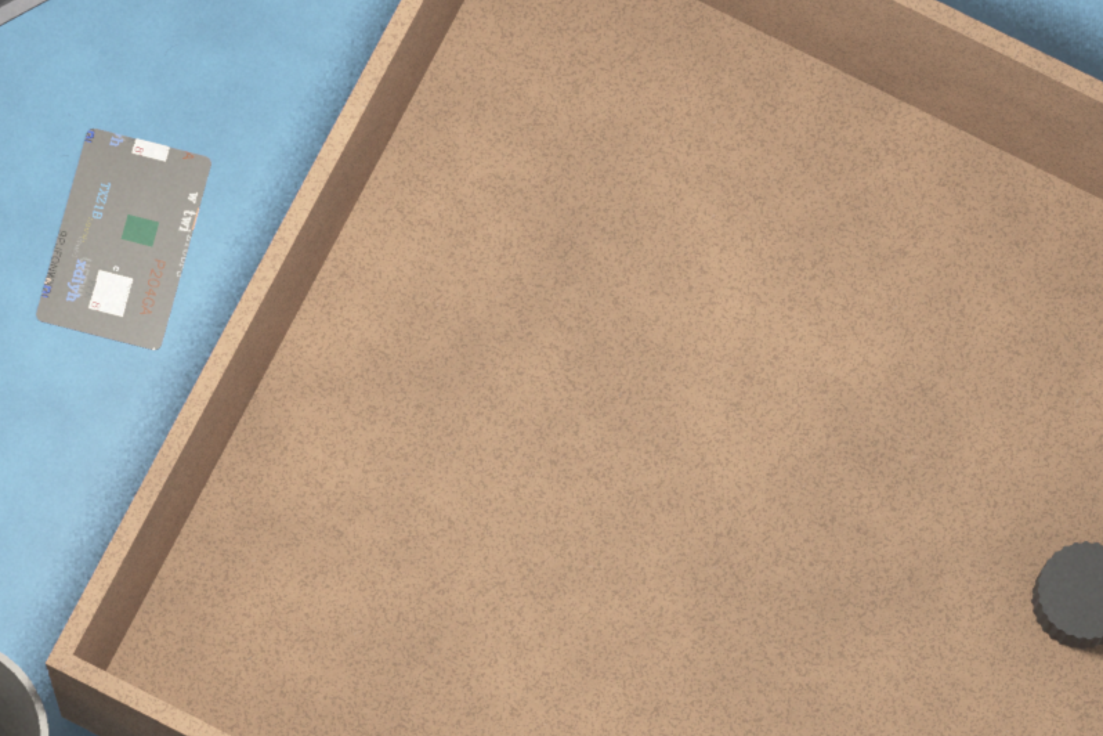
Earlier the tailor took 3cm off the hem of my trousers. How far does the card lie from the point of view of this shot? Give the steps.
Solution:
Actual span: about 8.5 cm
Opposite edges: (97, 335), (150, 143)
Span in the image = sqrt((150 - 97)^2 + (335 - 143)^2) = 199 px
Focal length: about 5570 px
Depth = focal length * actual span / span in the image = 5570 * 8.5 / 199 = 237.9 cm
